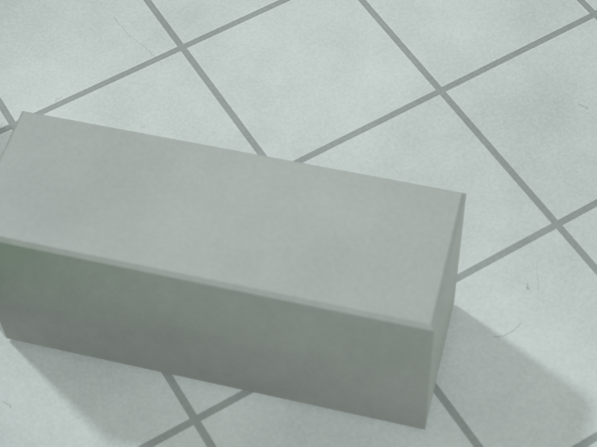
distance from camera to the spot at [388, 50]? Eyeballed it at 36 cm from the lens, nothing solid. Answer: Roughly 35.4 cm.
